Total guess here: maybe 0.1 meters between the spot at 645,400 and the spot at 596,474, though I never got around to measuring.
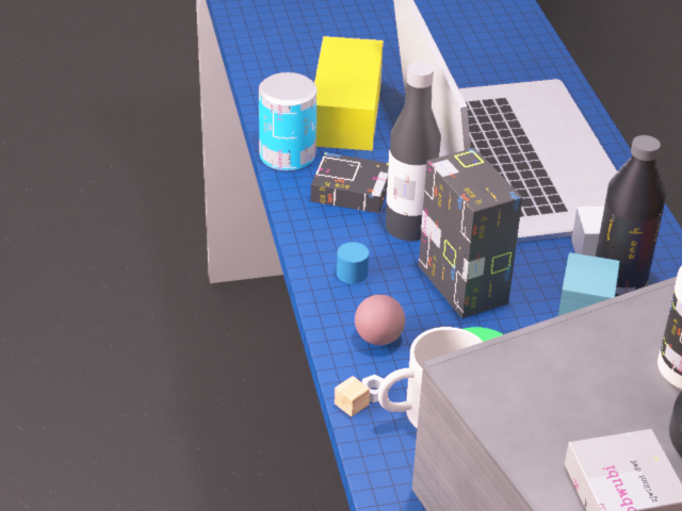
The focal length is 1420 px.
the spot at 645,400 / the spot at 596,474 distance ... 0.137 meters
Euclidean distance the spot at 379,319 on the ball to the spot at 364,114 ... 0.39 meters
